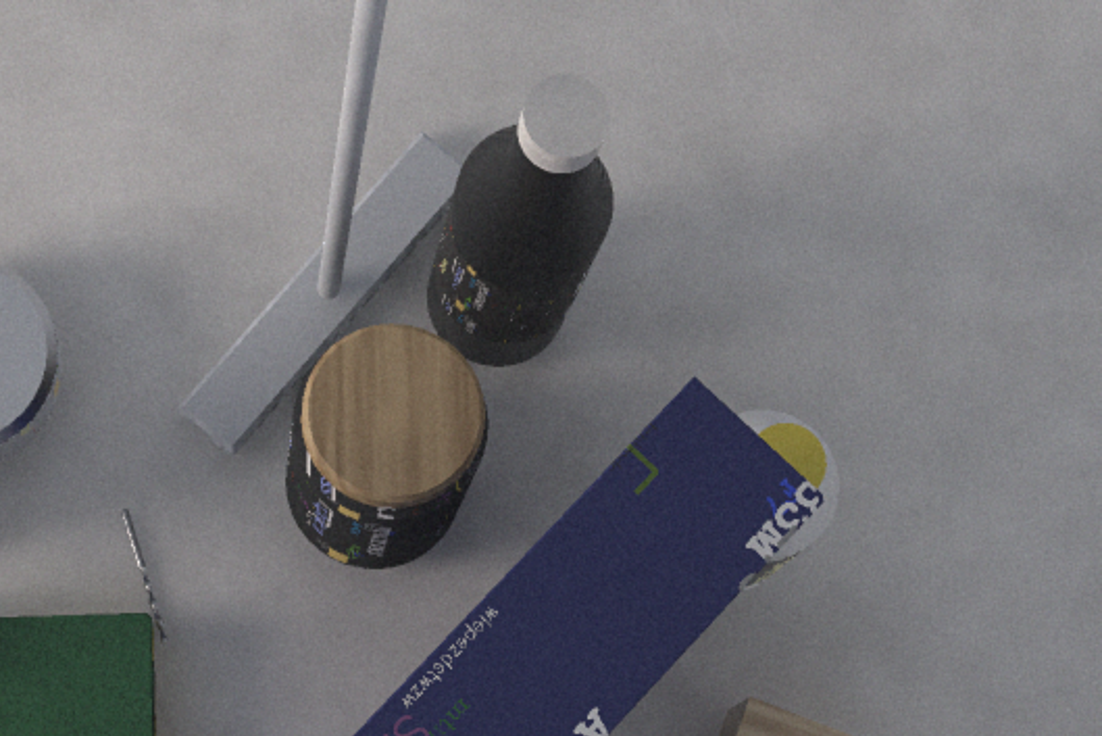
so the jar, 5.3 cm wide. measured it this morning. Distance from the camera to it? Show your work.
True size = 5.3 cm (as stated)
Endpoints: (293, 407), (470, 483)
Size in the image = √((470 − 293)² + (483 − 407)²) = 193 px
Focal length ≈ 2610 px
Depth = focal length × true size / size in the image = 2610 × 5.3 / 193 = 71.7 cm
